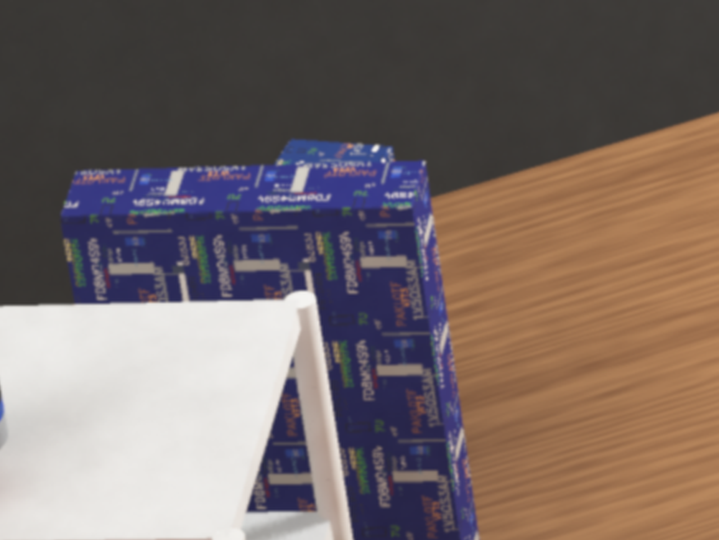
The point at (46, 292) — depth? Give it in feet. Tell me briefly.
It's about 16.5 feet away.
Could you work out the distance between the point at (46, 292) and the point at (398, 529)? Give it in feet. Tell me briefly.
Close to 2.5 feet.
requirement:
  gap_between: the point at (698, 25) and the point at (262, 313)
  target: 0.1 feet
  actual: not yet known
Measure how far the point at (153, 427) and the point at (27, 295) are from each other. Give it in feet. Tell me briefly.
Straight line: 3.3 feet.
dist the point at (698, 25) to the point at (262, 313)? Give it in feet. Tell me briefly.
I'd say 3.4 feet.
